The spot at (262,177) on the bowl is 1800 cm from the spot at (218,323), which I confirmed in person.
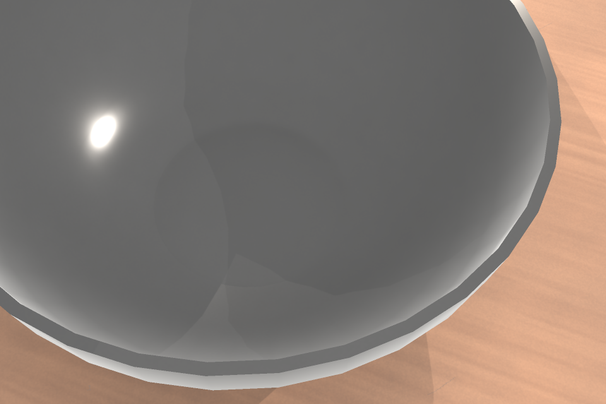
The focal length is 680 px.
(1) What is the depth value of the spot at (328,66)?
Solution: 26.4 cm
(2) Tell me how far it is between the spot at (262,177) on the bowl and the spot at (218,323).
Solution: Roughly 6.1 cm. The 1800 cm figure must have the wrong number or unit.
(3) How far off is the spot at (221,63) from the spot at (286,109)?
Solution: 3.1 cm
